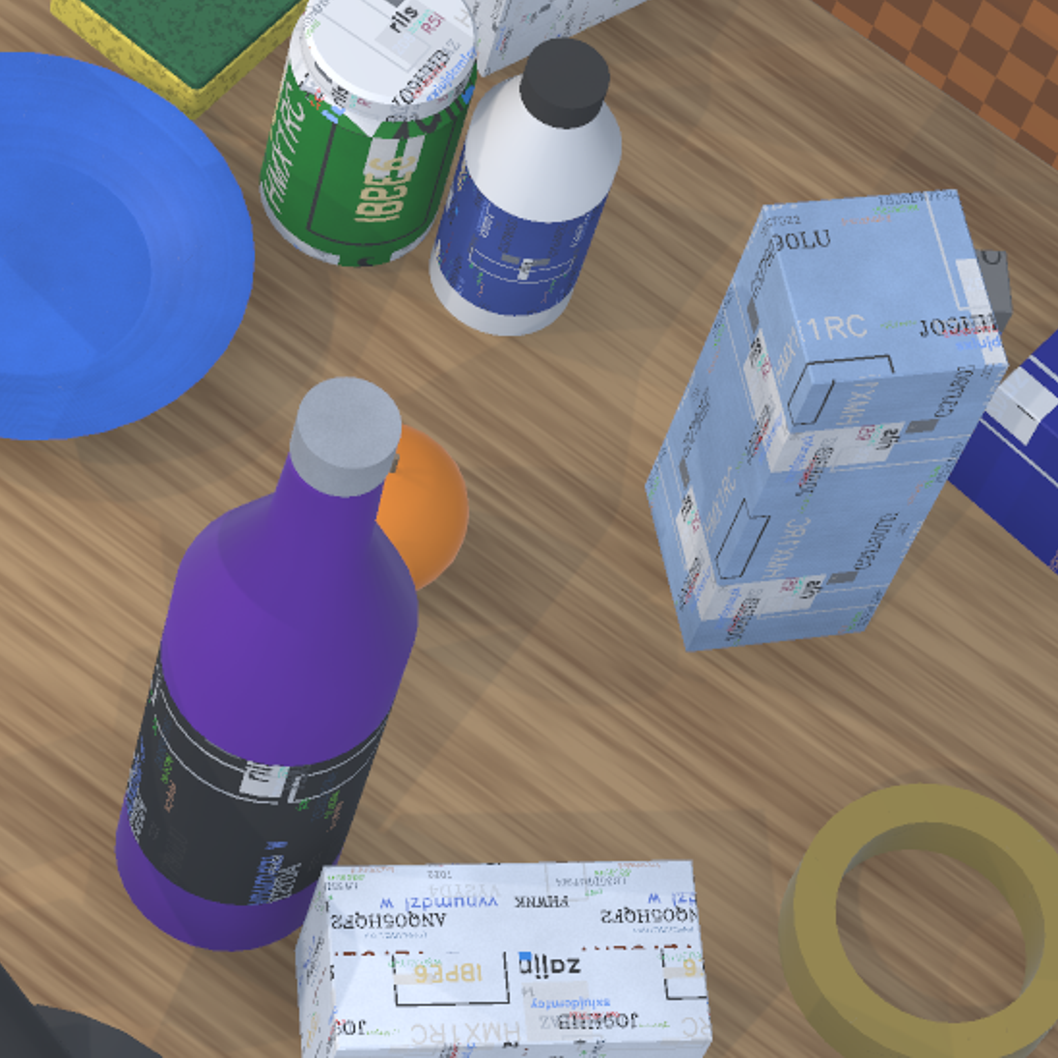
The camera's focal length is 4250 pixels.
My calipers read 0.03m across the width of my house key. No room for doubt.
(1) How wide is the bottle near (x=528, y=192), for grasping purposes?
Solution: 0.05m.
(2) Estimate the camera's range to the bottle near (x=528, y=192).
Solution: 1.51m.
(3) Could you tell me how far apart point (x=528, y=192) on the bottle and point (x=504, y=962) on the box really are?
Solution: 0.29m.
